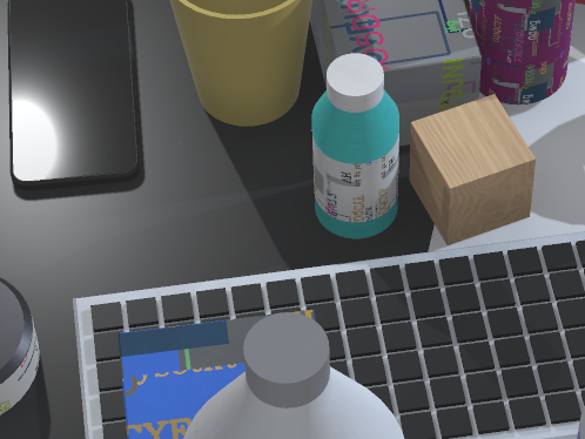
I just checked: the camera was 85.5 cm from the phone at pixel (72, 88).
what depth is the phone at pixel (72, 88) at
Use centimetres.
85.5 cm
